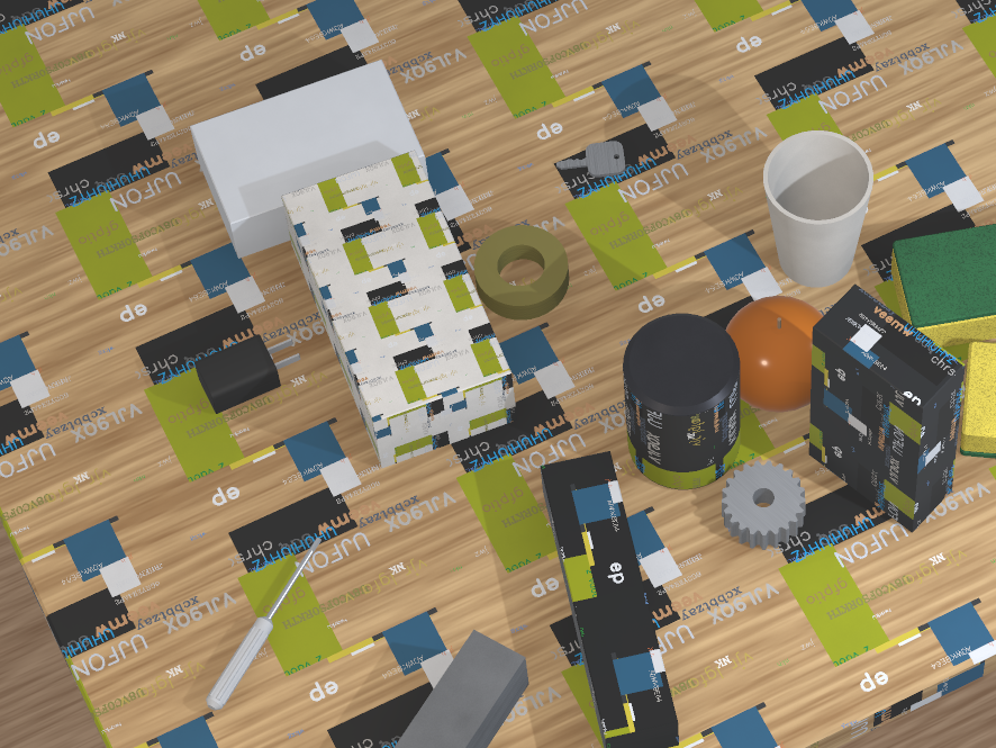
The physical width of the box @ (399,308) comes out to 0.1m.
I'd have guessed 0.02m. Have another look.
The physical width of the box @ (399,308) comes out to 0.1m.
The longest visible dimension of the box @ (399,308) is 0.2m.
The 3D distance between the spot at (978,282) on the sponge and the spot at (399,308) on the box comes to 0.38m.
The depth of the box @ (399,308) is 2.33m.
